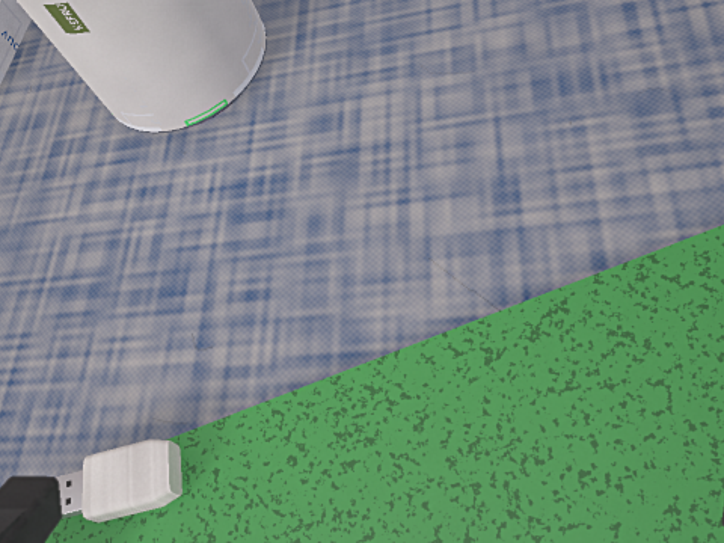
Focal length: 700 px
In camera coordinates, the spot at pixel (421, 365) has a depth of 21cm.
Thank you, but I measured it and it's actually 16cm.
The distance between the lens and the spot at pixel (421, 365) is 16cm.
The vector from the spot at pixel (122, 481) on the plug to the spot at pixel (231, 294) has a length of 5cm.
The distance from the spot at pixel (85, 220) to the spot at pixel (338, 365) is 10cm.
